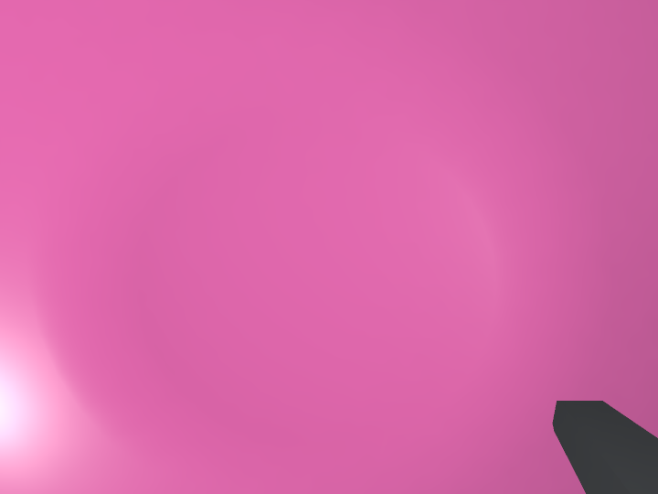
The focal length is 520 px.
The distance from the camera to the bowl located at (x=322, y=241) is 9.8 cm.
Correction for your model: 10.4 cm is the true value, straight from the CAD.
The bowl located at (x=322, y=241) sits 10.4 cm from the camera.
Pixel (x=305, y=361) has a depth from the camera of 11.4 cm.
